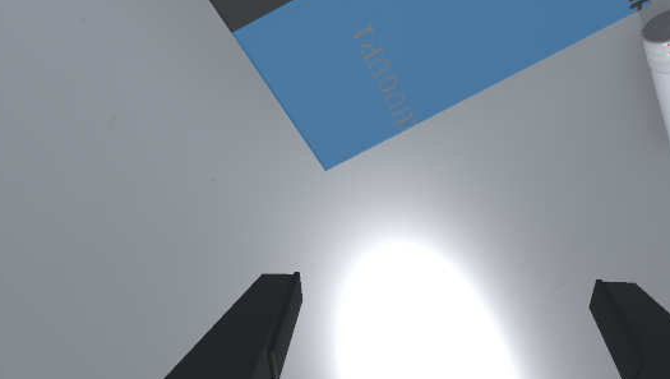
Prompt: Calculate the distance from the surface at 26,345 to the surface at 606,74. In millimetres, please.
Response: 254

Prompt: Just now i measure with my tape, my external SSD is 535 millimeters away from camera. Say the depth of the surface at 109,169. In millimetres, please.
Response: 173

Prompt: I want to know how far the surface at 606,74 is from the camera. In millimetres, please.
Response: 176

